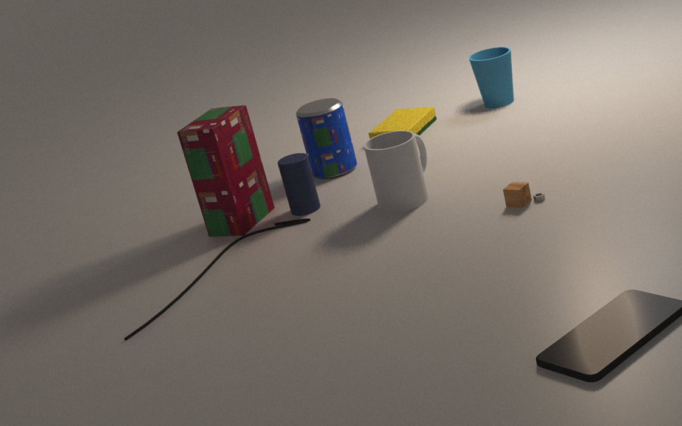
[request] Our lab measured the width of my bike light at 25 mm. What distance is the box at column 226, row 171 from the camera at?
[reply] about 1605 mm
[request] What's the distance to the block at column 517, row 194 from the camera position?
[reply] about 1488 mm
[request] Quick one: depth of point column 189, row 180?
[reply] about 1940 mm
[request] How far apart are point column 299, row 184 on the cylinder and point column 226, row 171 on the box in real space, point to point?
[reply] about 108 mm
